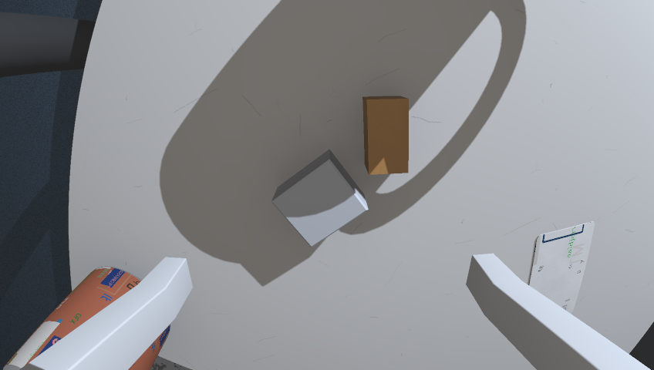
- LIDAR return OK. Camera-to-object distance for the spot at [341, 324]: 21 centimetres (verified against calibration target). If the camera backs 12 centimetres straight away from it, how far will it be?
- 33 centimetres
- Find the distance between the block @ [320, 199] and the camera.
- 15.7 centimetres
